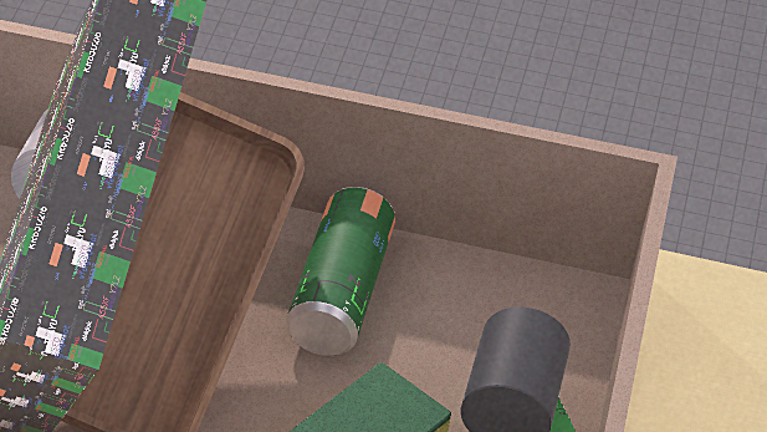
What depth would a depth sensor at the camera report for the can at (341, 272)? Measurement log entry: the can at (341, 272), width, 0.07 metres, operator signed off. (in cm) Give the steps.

Real span = 7.0 cm (from the question)
Edges: (307, 259), (374, 282)
Apparent span = √((374 - 307)² + (282 - 259)²) = 71 px
Focal length ≈ 2070 px
Distance = focal length × real span / apparent span = 2070 × 7.0 / 71 = 204.1 cm
